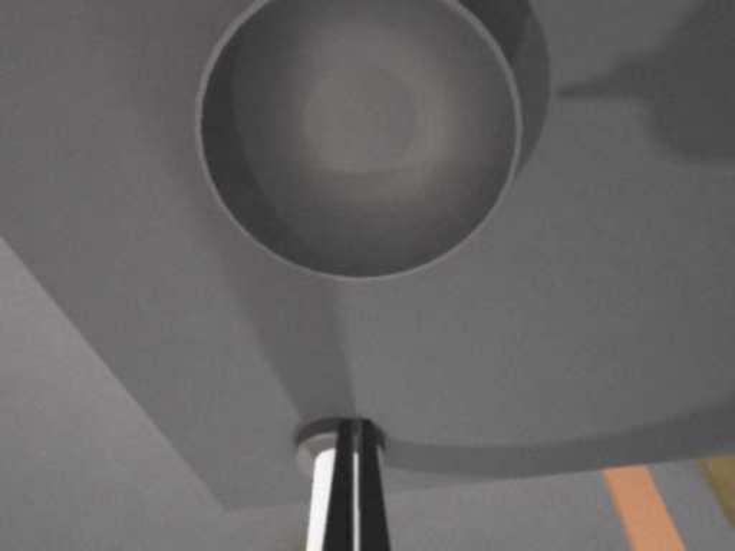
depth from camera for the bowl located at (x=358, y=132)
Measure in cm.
approximately 29.4 cm

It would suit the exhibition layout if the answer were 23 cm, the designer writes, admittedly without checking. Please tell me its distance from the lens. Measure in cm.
approximately 29.4 cm

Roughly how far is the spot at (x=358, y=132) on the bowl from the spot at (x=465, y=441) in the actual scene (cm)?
approximately 33.6 cm

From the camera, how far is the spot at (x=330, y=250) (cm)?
approximately 31.3 cm

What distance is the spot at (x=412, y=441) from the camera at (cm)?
approximately 49.4 cm

